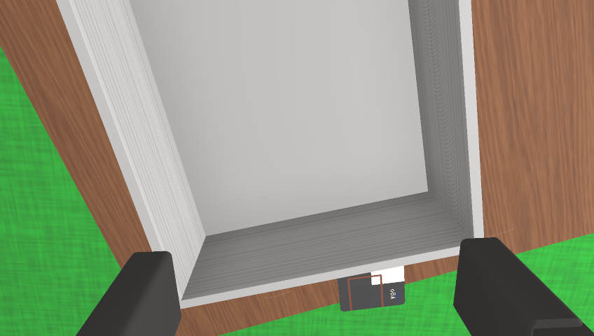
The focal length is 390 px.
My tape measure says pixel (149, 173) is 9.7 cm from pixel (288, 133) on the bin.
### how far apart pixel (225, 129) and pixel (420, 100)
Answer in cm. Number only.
13.4

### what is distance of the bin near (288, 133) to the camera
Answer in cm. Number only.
27.2

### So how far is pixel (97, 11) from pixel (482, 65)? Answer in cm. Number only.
23.5

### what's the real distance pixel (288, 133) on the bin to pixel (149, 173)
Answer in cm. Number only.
9.7

